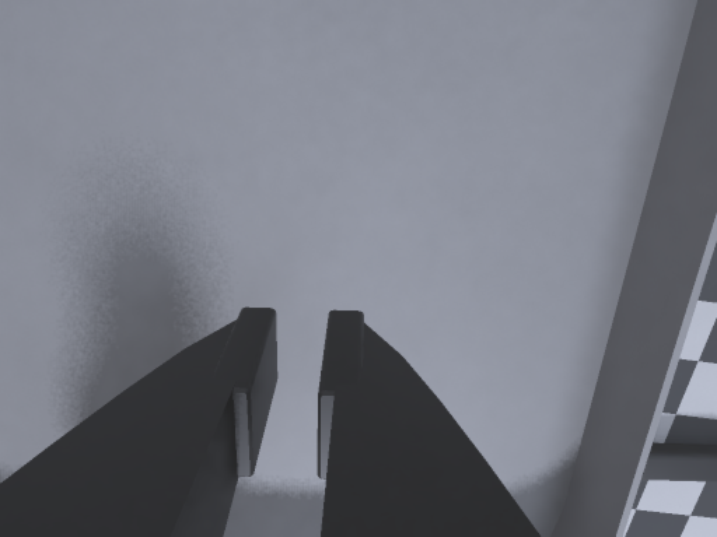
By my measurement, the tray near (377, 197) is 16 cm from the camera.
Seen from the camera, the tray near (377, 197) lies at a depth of 16 cm.
